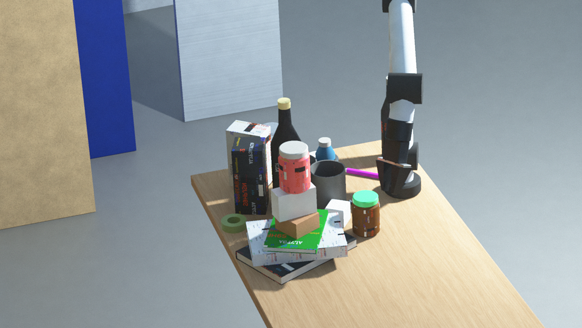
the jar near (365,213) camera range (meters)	4.3
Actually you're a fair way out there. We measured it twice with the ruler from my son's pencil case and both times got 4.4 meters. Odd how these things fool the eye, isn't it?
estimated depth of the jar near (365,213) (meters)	4.4
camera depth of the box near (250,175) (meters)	4.5
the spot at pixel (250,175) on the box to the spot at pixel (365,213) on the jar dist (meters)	0.3
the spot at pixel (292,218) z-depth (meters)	4.3
